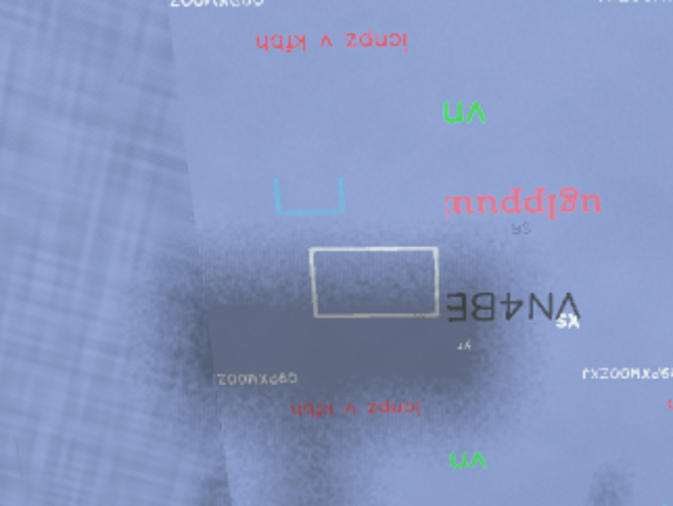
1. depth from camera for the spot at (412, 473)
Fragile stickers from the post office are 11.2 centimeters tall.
Approx. 23.6 centimeters
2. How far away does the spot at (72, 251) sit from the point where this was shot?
Approx. 24.5 centimeters
